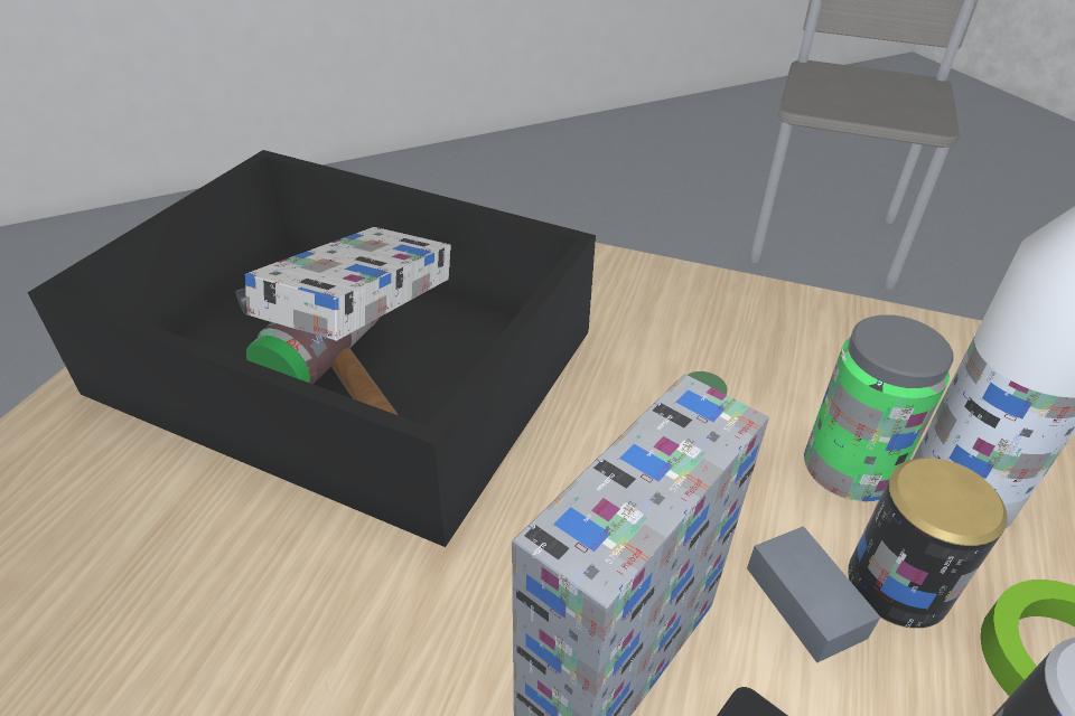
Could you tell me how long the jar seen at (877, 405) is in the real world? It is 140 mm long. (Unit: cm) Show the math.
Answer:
Actual span = 14.0 cm (as stated)
There's nothing to calculate: the length is 14.0 cm.
